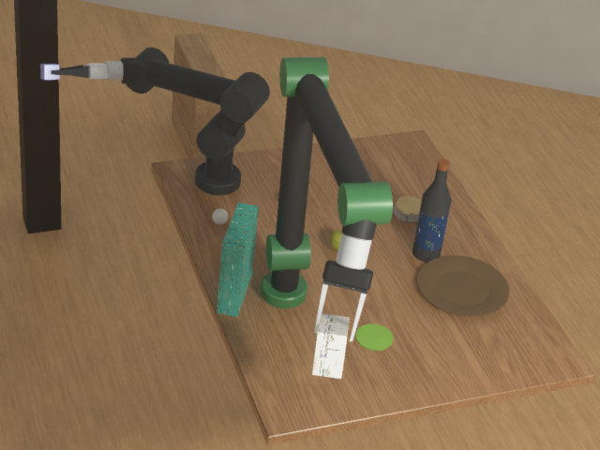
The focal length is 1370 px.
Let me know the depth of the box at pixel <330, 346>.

Maybe 2.83 m.

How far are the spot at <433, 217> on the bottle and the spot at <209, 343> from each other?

Around 1.37 m.

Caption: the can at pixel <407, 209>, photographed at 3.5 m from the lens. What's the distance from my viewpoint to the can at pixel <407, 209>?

No need to estimate: it's 3.5 m.

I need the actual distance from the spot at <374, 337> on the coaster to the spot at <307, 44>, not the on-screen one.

I get 2.92 m.

